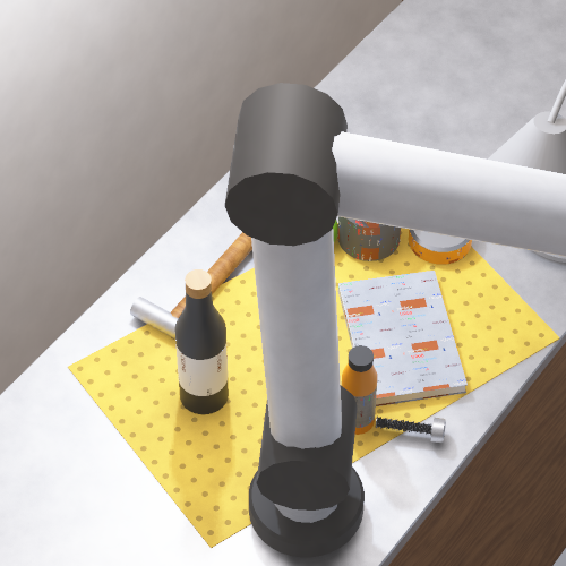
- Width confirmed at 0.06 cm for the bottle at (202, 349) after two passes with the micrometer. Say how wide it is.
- Roughly 0.06 meters. The 0.06 cm figure must have the wrong number or unit.
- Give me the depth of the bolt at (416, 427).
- 2.35 meters.
